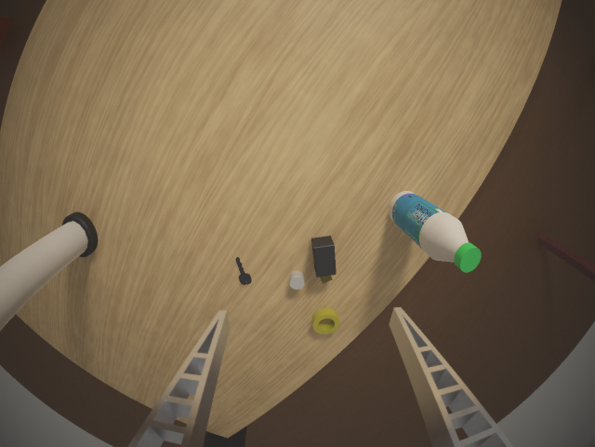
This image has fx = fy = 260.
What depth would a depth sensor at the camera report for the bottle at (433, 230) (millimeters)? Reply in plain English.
Close to 283 millimetres.

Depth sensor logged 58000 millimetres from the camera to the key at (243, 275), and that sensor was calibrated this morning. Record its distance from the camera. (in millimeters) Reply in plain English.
I think there's been a mix-up: it looks like 438 millimetres, not 58000 millimetres.

